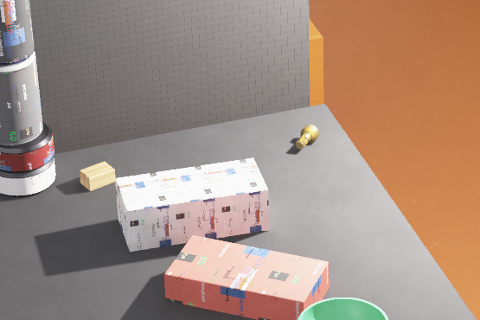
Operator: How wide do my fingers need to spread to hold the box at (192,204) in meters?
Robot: 0.09 m
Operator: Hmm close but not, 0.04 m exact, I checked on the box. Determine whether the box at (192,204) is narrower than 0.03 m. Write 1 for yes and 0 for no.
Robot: 0
